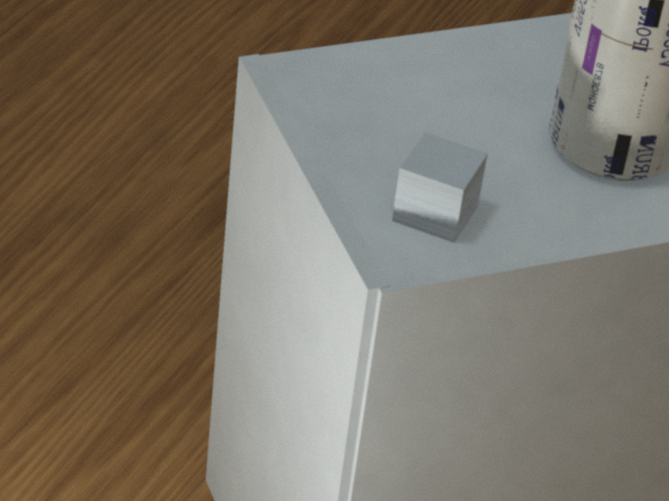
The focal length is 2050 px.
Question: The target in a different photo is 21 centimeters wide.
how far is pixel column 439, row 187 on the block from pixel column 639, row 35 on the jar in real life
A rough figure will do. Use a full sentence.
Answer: A straight line from pixel column 639, row 35 on the jar to pixel column 439, row 187 on the block would be 12 centimeters long.

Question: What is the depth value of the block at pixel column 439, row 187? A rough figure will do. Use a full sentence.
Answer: The block at pixel column 439, row 187 sits 101 centimeters from the camera.

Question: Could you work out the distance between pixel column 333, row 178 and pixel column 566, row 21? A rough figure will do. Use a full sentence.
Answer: Measured point to point, pixel column 333, row 178 and pixel column 566, row 21 are 21 centimeters apart.

